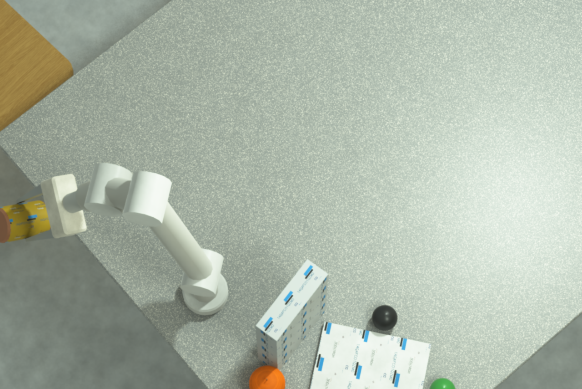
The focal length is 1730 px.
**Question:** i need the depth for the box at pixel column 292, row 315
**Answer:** About 11.6 ft

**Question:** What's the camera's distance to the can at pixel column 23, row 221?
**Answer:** About 11.7 ft

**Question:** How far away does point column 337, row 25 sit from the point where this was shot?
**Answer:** About 13.3 ft

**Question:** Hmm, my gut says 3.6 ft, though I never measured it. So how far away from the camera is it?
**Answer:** About 13.3 ft

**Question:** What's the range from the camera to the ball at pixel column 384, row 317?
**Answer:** About 12.4 ft

